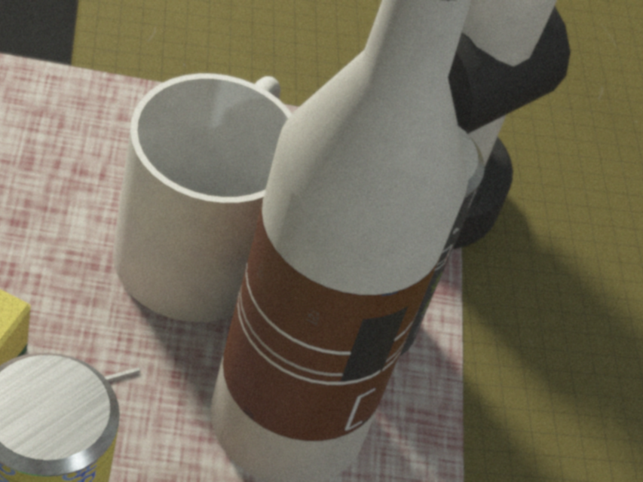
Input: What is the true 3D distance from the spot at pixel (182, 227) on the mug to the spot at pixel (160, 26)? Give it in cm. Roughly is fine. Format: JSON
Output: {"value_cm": 22}
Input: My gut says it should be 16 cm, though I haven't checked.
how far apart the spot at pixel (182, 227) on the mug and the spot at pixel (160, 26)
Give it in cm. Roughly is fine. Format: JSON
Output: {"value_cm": 22}
